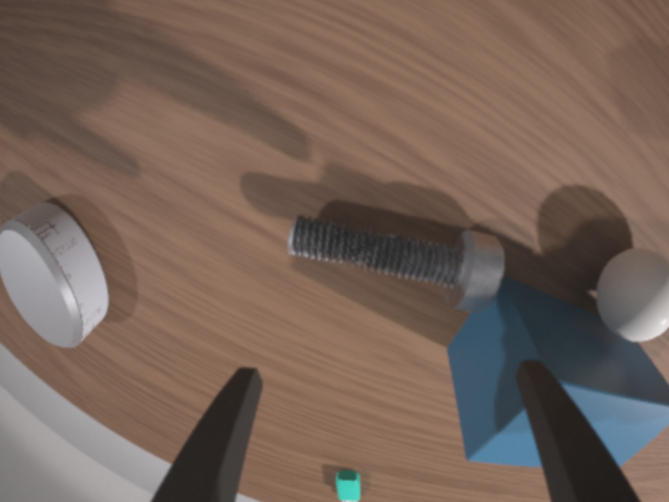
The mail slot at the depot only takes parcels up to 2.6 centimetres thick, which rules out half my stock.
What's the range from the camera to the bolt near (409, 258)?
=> 11.8 centimetres
